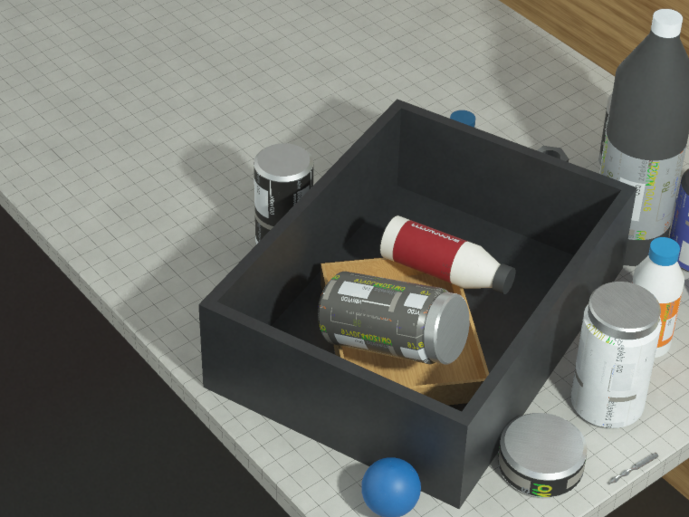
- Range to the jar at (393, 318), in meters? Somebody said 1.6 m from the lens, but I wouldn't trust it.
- 1.54 m.
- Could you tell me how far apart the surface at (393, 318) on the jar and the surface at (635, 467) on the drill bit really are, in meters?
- 0.28 m.
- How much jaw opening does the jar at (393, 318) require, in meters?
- 0.08 m.
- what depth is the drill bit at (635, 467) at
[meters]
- 1.55 m.
